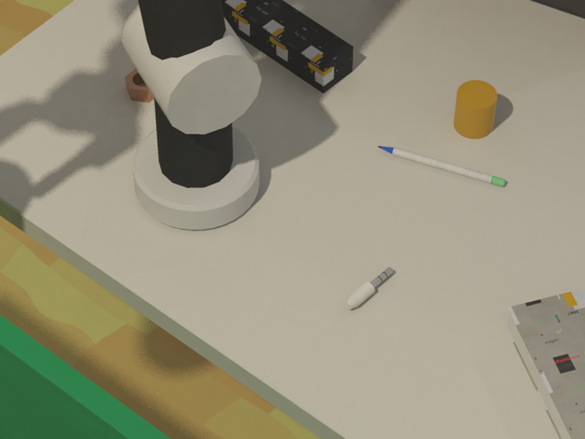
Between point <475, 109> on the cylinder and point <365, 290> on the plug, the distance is 0.23 meters.
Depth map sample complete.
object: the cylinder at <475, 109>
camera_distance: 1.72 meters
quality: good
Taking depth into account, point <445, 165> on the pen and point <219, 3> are 0.31 meters apart.
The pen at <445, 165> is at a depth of 1.72 meters.
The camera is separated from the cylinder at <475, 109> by 1.72 meters.
